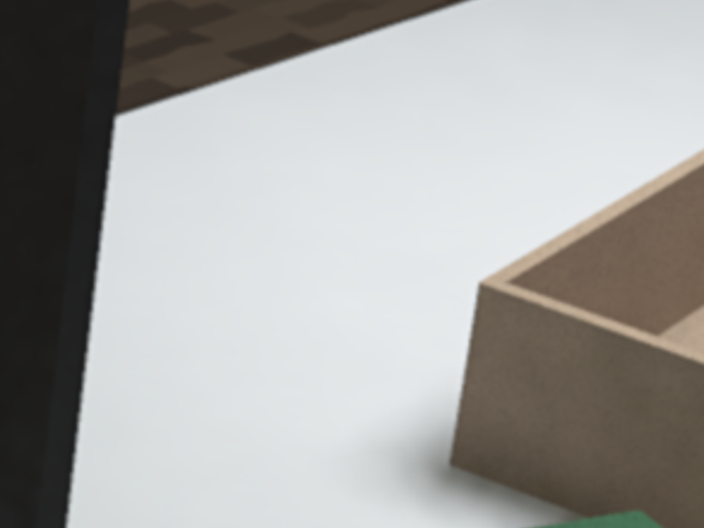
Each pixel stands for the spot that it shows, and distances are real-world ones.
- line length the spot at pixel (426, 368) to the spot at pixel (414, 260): 0.11 m
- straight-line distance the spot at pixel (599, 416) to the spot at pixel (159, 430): 0.16 m
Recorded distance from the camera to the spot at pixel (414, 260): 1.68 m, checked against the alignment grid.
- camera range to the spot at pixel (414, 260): 1.68 m
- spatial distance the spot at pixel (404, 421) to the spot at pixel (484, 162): 0.28 m
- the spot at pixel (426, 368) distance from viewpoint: 1.58 m
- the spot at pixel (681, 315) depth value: 1.65 m
